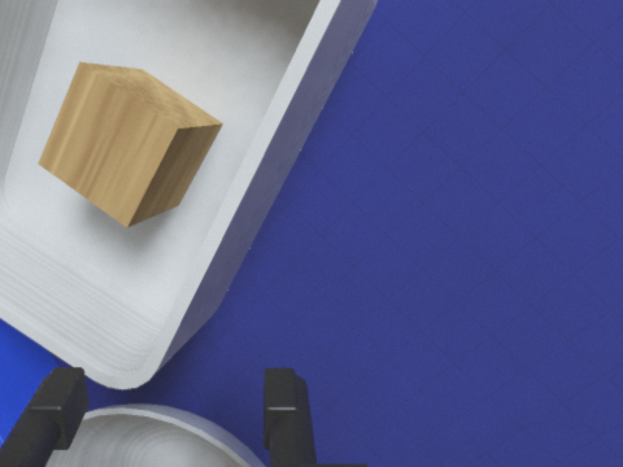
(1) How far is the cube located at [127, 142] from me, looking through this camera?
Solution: Somewhere near 18.6 centimeters.
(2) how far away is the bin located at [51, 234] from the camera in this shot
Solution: Approximately 25.8 centimeters.
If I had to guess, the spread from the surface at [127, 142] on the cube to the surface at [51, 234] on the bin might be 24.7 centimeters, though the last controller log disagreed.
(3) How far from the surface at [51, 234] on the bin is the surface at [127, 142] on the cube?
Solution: It's about 10.5 centimeters.
